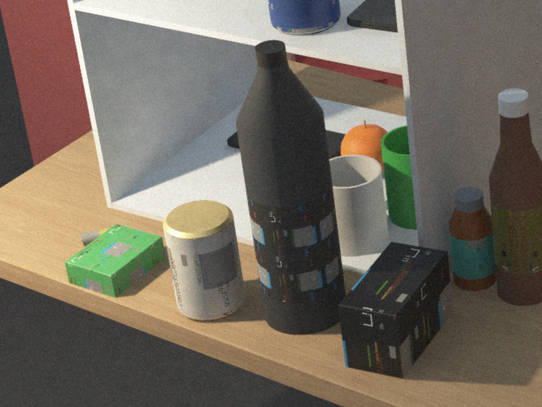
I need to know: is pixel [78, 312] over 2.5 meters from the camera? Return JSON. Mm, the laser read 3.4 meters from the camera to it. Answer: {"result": true}
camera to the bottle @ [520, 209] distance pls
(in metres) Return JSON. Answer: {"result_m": 2}
